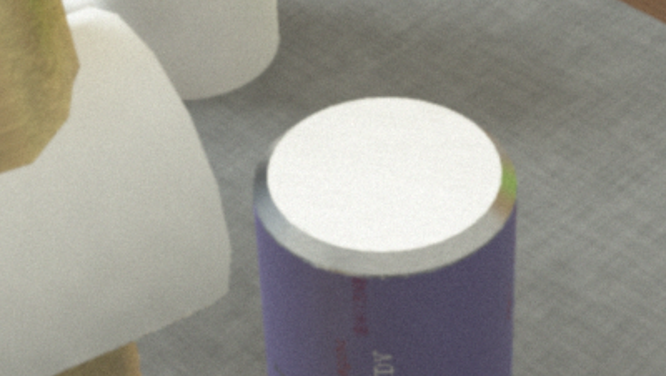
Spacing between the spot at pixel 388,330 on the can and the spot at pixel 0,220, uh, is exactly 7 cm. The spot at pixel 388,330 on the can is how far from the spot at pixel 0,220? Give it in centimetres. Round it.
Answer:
7 cm
